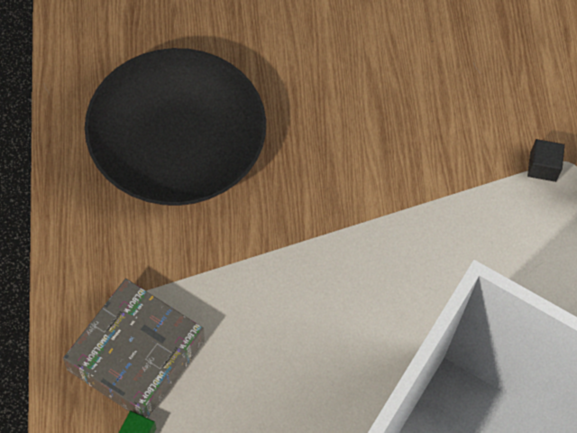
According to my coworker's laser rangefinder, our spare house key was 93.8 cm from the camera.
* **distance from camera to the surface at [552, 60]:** 116.6 cm
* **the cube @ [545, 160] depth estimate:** 109.1 cm
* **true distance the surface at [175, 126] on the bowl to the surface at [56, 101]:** 10.9 cm
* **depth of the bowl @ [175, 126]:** 111.7 cm
